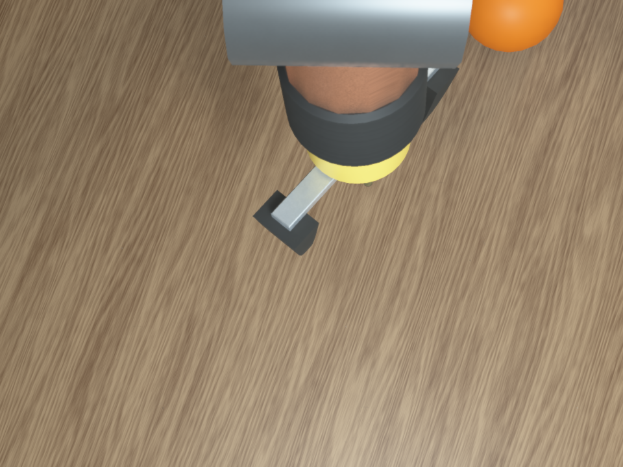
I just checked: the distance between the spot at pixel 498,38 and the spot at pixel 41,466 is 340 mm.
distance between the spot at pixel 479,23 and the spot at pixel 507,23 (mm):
16
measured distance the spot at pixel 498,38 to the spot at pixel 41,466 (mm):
340
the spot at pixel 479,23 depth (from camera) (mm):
550
